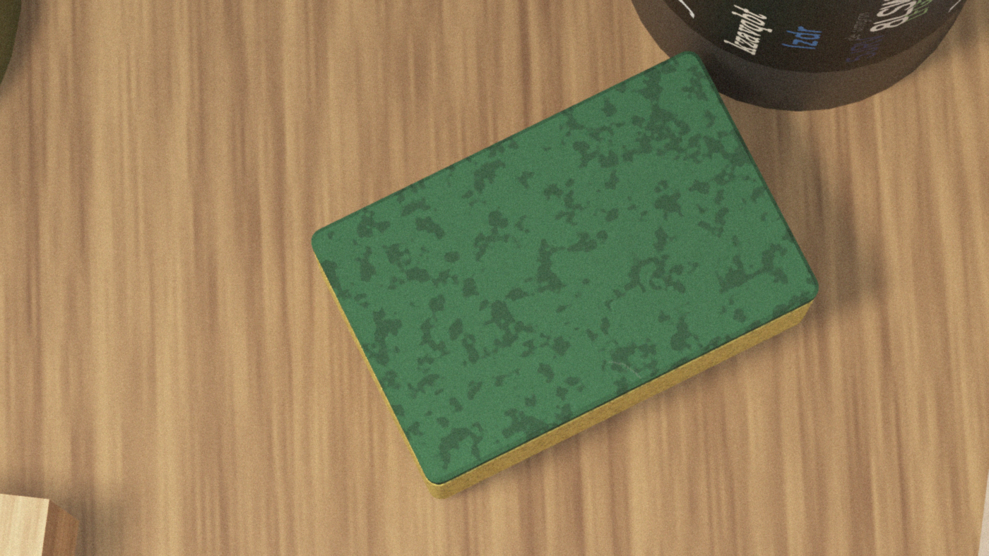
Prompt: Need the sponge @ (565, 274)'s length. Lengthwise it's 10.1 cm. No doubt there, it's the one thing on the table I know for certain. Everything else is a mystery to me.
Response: 10.1 cm.

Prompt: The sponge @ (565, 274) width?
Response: About 7 cm.

